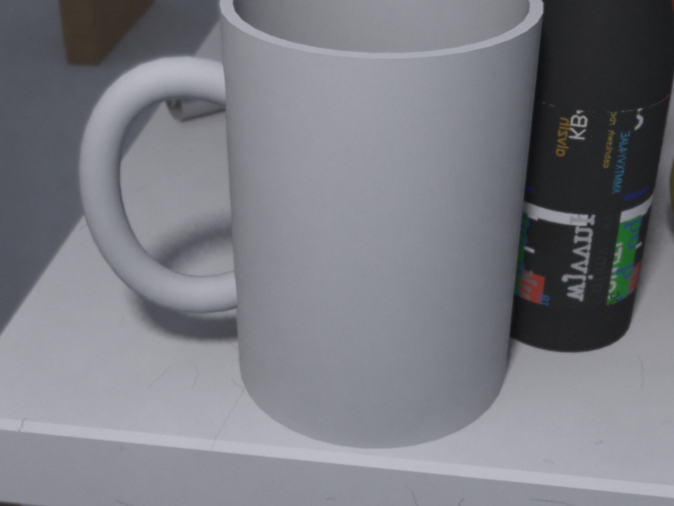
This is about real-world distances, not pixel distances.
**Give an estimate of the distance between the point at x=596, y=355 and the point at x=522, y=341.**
21 millimetres.

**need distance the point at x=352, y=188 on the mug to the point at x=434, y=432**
74 millimetres.

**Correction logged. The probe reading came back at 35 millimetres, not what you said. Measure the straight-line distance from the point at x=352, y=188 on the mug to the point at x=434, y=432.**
35 millimetres.

